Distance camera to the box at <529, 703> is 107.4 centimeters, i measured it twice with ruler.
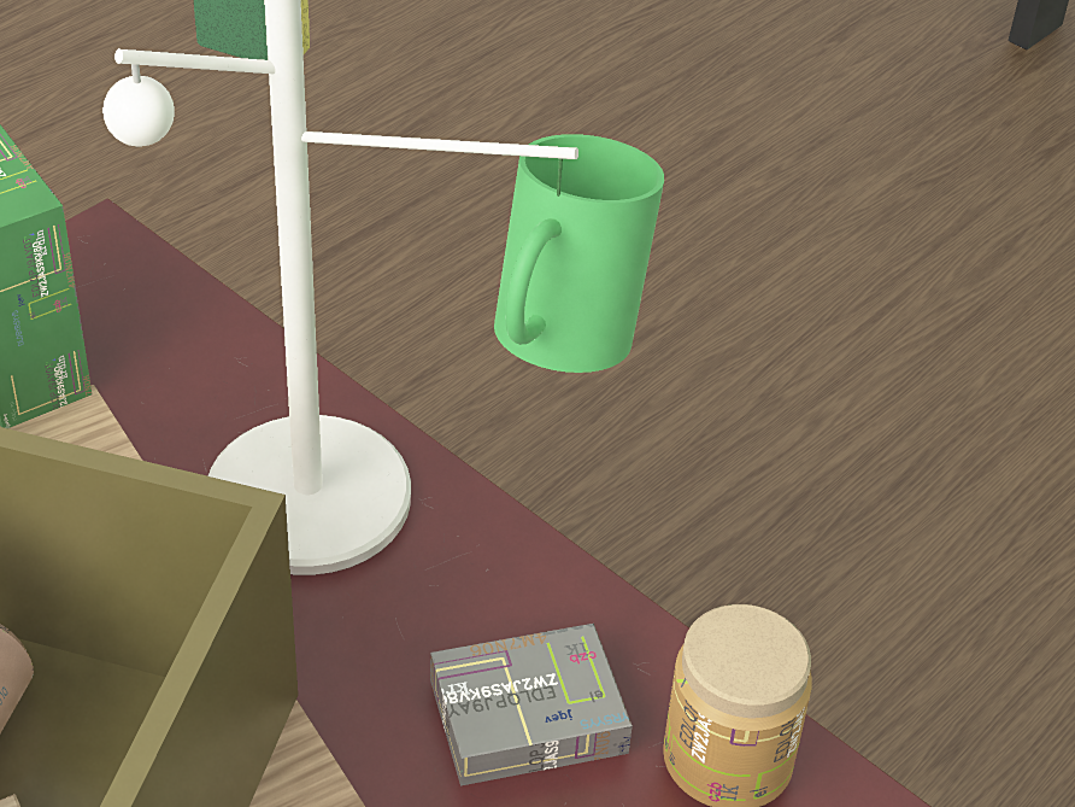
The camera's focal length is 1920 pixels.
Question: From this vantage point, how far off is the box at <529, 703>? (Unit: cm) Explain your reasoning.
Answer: Distance from the camera = 107.4 cm (given)
There's nothing to calculate: the depth is 107.4 cm.
